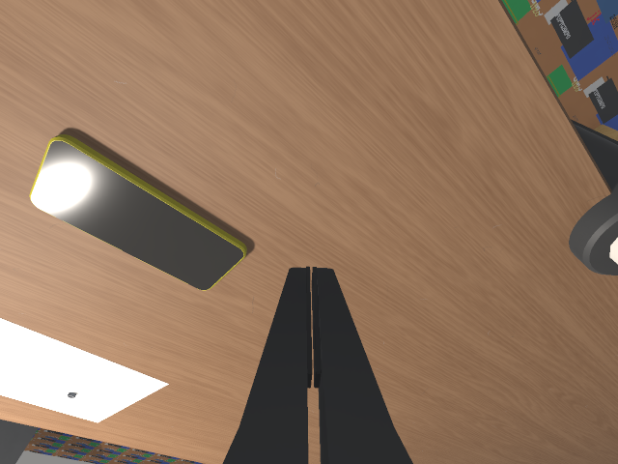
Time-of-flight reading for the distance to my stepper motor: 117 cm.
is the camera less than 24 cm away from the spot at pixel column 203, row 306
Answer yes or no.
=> no
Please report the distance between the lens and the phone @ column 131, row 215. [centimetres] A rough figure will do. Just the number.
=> 24
